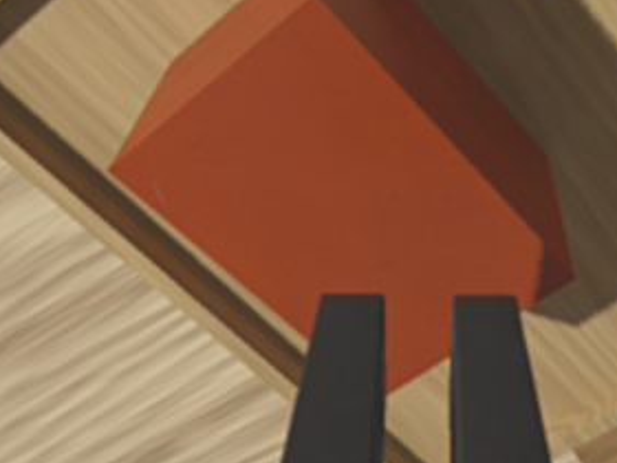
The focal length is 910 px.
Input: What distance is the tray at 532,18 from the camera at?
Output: 0.187 m
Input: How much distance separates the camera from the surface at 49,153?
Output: 0.216 m
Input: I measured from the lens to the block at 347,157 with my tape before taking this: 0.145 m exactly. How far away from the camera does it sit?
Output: 0.145 m
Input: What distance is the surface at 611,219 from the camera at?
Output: 0.196 m
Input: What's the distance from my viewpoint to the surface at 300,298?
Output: 0.162 m
